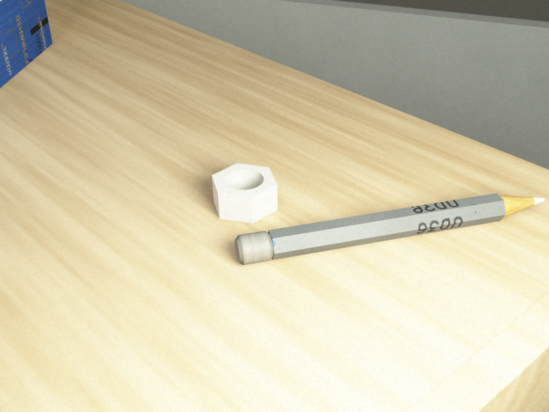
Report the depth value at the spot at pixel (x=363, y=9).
Looks like 0.796 m.

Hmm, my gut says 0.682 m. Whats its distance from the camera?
I'd estimate 0.796 m.

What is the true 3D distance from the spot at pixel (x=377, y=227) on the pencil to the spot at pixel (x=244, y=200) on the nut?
0.042 m or so.

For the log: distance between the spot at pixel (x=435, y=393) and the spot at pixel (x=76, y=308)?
0.098 m

